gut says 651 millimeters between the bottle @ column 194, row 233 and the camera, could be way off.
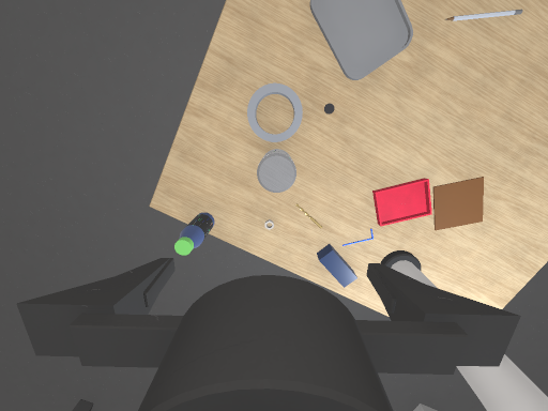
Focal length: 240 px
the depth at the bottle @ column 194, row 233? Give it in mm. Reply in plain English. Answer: Seen from the camera, the bottle @ column 194, row 233 lies at a depth of 447 millimeters.
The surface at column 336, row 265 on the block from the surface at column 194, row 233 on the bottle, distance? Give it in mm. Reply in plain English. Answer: From the surface at column 336, row 265 on the block to the surface at column 194, row 233 on the bottle it is 315 millimeters.
